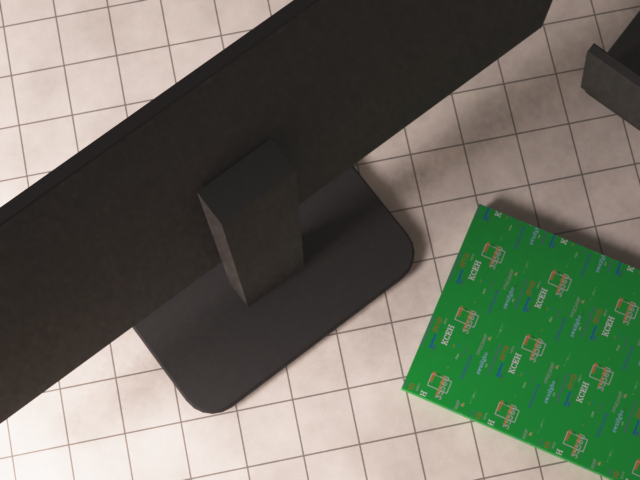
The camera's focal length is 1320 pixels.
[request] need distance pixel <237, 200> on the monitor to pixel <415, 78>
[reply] Somewhere around 184 mm.
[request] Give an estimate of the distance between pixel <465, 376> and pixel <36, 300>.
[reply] Approximately 390 mm.
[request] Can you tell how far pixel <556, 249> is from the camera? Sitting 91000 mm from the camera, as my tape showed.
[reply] 91000 mm can't be right. It looks like about 1052 mm.
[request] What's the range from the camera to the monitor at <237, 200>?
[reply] It's about 785 mm away.
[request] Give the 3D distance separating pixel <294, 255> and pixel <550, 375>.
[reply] Approximately 222 mm.
